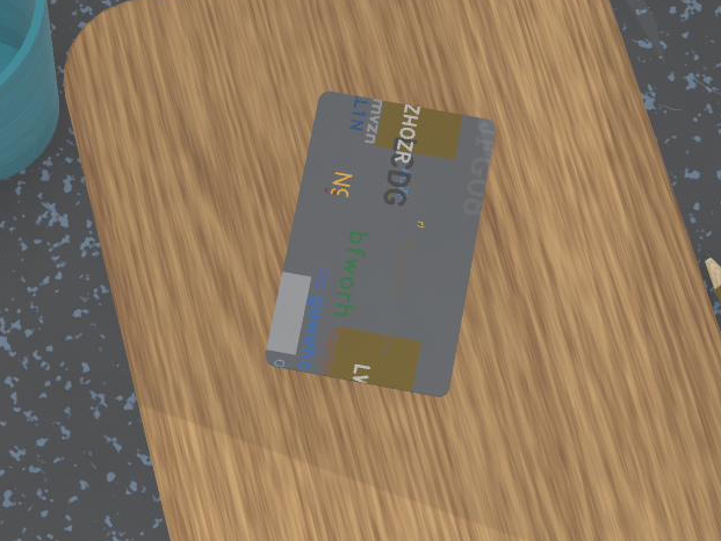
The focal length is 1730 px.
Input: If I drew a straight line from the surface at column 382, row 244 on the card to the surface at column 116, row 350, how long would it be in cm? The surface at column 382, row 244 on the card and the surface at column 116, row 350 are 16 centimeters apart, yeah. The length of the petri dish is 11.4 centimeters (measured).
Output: 16 centimeters
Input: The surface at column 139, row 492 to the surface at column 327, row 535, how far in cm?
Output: about 15 centimeters
